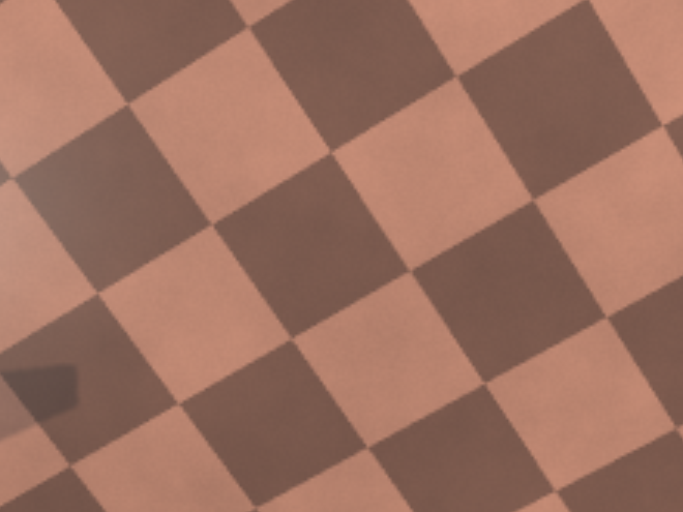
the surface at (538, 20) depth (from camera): 0.196 metres
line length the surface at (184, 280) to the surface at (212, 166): 0.03 metres
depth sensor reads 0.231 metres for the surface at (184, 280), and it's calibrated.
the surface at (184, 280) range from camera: 0.231 metres
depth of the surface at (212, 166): 0.22 metres
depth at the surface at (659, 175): 0.204 metres
